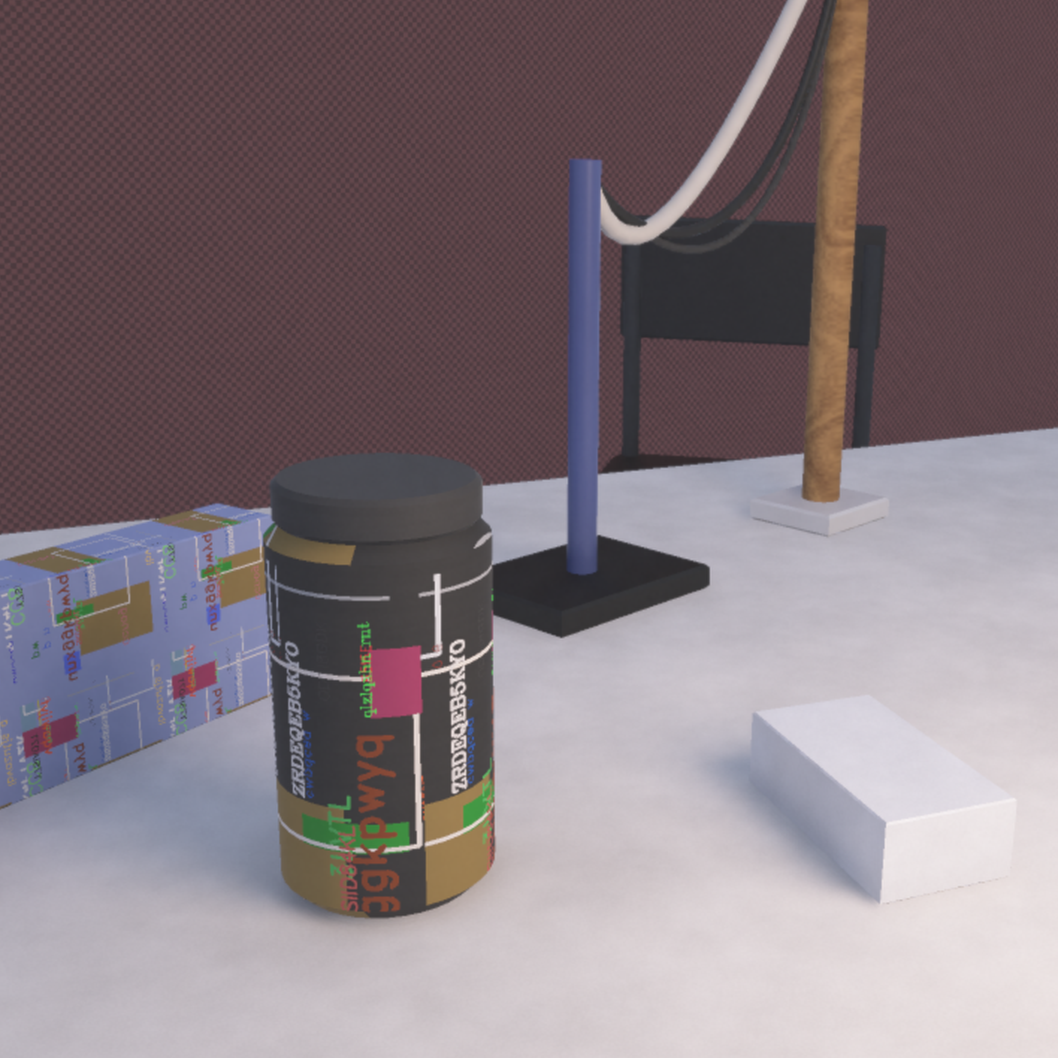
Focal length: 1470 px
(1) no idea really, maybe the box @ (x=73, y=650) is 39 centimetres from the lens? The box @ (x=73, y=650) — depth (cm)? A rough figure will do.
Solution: 59 centimetres.
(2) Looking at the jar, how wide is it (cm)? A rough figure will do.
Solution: 7 centimetres.
